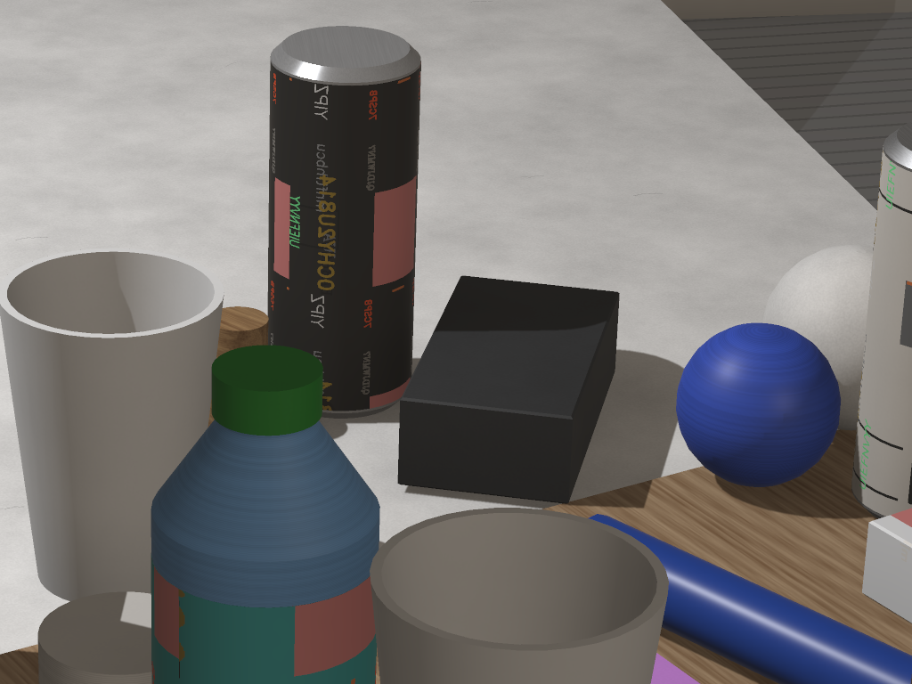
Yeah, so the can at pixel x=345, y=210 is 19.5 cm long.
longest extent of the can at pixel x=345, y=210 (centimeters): 19.5
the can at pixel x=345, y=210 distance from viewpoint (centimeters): 157
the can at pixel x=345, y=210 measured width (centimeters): 7.3
